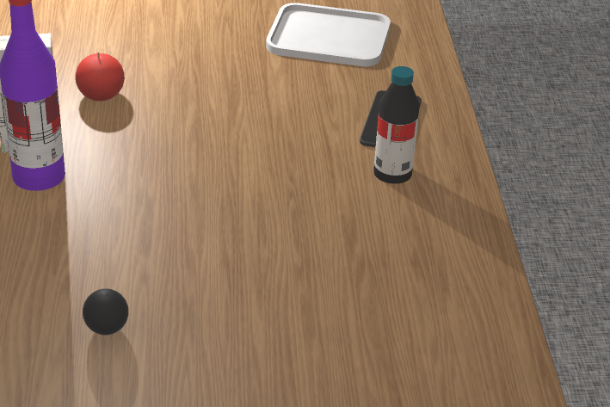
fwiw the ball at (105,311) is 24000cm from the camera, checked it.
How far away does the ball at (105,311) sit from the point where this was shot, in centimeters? I think there's been a mix-up: it looks like 154cm, not 24000cm.
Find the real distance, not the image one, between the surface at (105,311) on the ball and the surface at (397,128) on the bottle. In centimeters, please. 50cm
